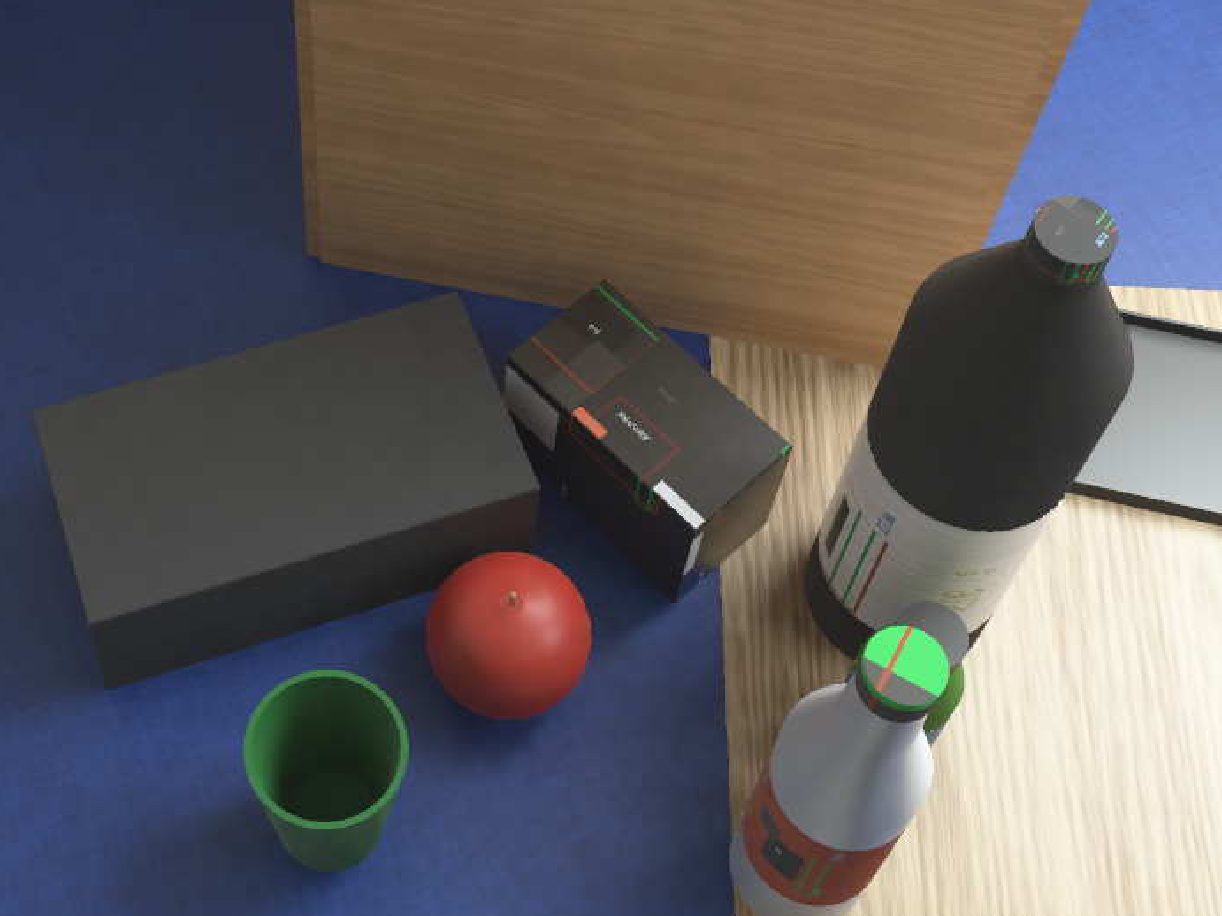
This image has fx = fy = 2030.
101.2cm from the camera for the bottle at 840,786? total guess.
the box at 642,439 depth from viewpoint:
94.3cm
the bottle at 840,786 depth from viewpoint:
77.1cm
